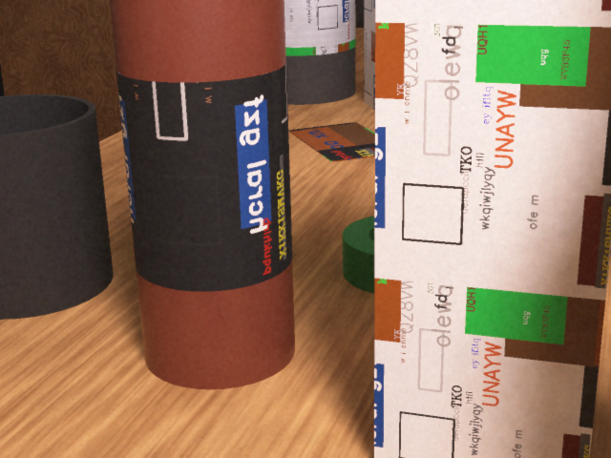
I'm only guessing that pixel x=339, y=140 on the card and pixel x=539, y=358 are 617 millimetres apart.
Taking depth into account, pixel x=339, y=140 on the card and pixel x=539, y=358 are 400 millimetres apart.
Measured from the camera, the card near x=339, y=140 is 654 millimetres away.
